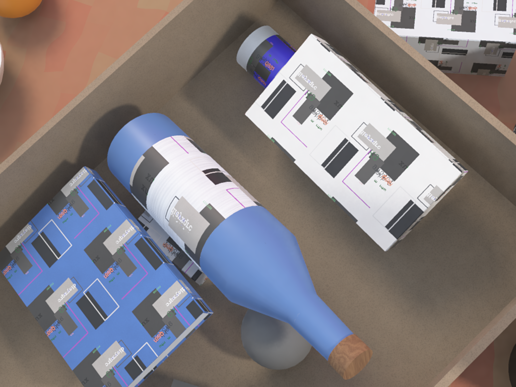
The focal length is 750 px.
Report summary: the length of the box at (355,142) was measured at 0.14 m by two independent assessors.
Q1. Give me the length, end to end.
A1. 0.14 m, as you mentioned.

